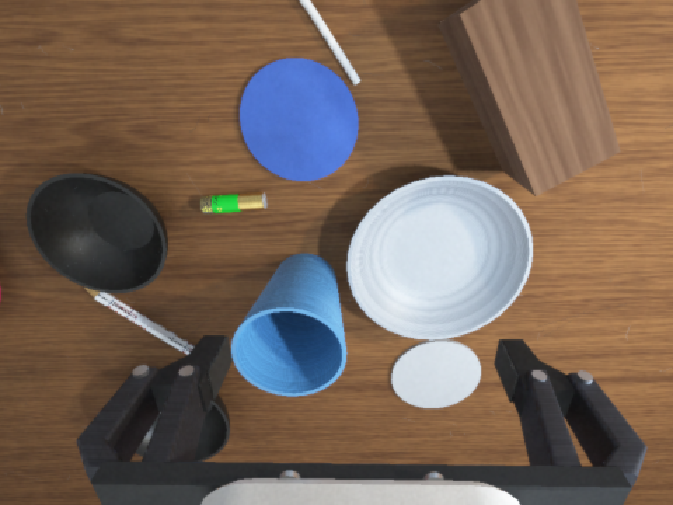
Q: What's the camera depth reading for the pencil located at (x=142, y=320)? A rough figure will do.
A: 0.37 metres
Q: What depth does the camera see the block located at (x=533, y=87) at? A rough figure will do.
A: 0.22 metres
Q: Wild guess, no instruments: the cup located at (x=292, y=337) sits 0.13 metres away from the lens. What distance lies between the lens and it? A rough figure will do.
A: 0.33 metres
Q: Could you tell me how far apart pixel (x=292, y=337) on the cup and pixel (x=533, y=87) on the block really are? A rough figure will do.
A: 0.25 metres
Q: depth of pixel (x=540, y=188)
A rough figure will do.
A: 0.24 metres
